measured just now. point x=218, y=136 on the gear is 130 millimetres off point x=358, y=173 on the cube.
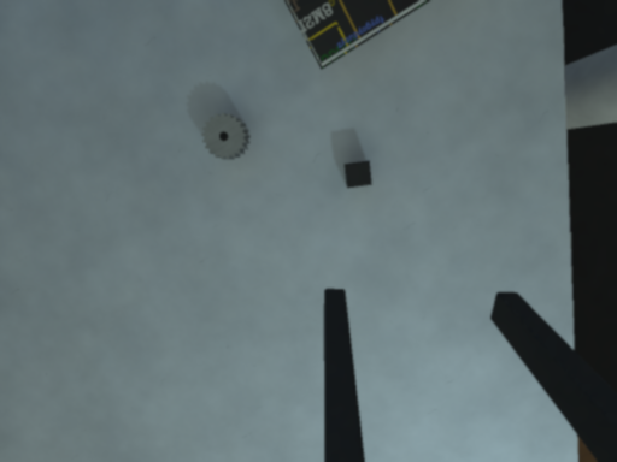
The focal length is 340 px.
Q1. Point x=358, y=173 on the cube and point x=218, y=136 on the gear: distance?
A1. From what you told me, 130 millimetres.

